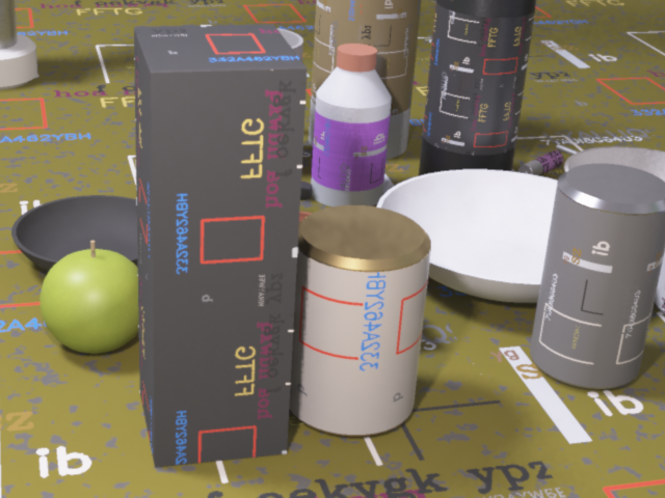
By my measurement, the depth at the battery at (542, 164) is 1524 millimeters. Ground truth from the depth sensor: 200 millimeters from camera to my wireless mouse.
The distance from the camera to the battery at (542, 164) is 1524 millimeters.
